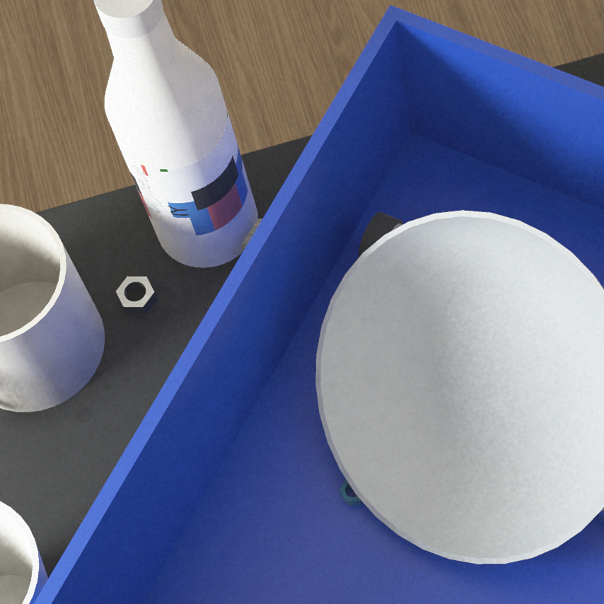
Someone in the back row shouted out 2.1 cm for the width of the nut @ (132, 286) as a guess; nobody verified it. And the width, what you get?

1.9 cm.

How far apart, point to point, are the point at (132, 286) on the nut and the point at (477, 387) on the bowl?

21.4 cm.

